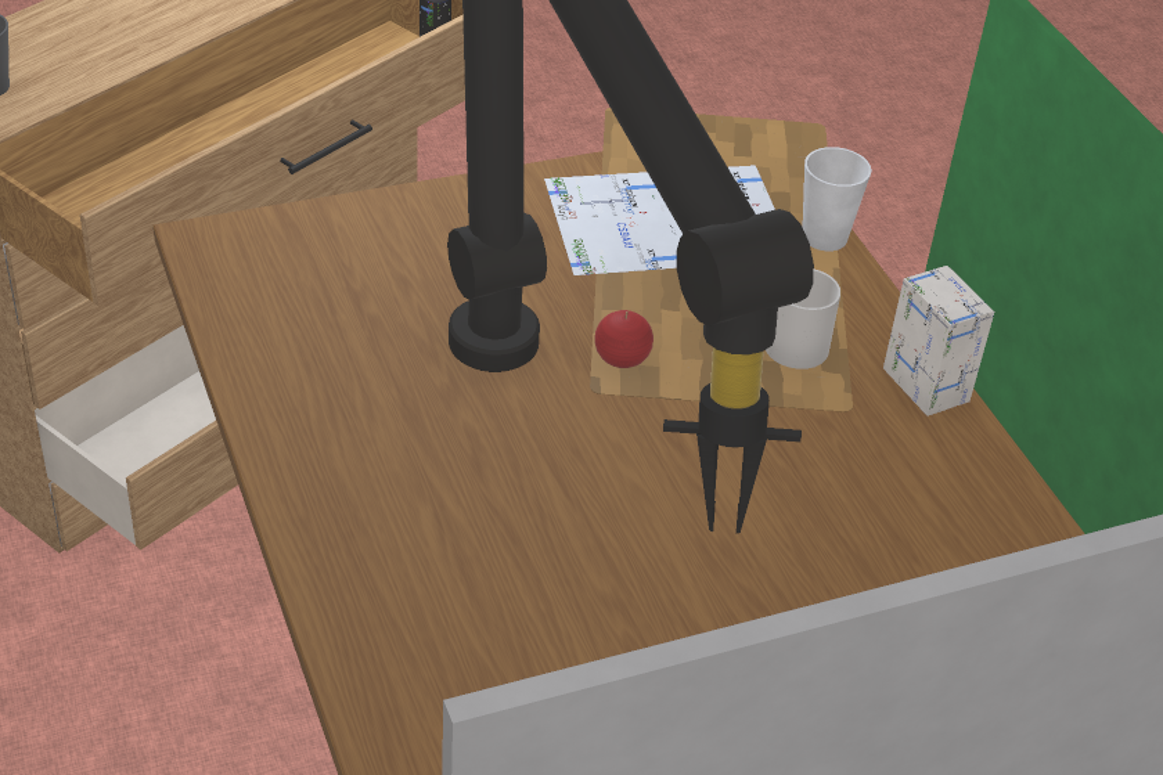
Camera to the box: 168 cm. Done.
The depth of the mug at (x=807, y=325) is 173 cm.
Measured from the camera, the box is 168 cm away.
